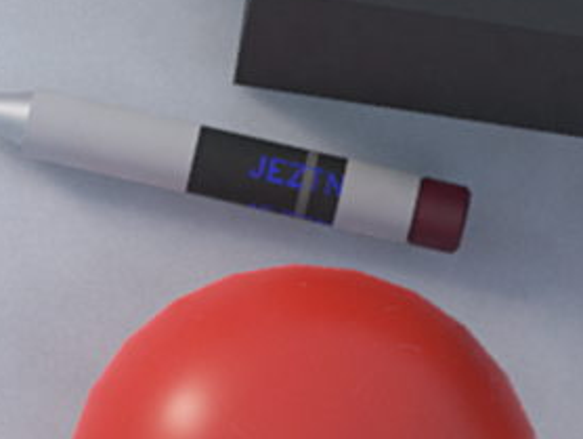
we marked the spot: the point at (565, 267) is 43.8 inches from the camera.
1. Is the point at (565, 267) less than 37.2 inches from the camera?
no
